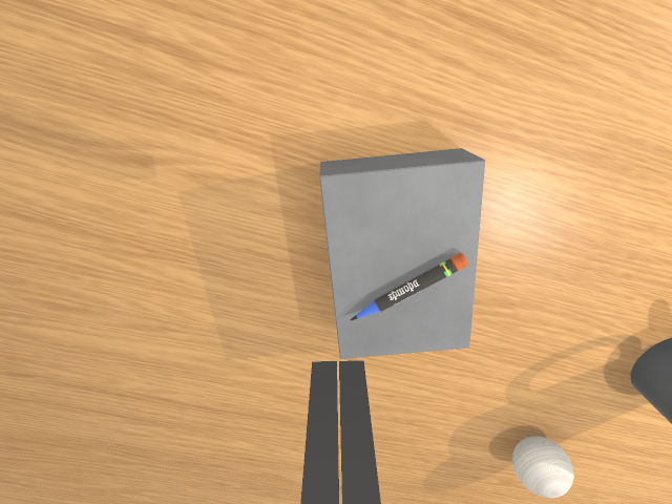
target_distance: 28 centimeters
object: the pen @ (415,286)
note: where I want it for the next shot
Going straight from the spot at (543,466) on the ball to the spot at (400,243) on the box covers 30 centimeters.
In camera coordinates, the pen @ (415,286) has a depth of 25 centimeters.
